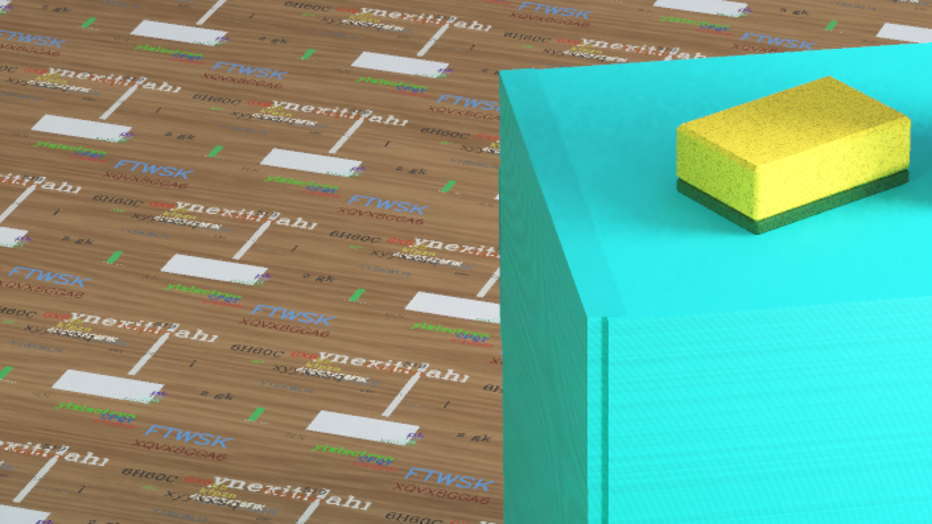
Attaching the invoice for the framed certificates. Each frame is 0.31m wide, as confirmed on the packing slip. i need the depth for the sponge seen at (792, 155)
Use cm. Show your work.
True size ≈ 10.2 cm
Endpoints: (681, 192), (907, 117)
Apparent size = √((907 − 681)² + (192 − 117)²) = 238 px
Focal length ≈ 4990 px
Distance = focal length × true size ÷ apparent size = 4990 × 10.2 ÷ 238 = 213.9 cm
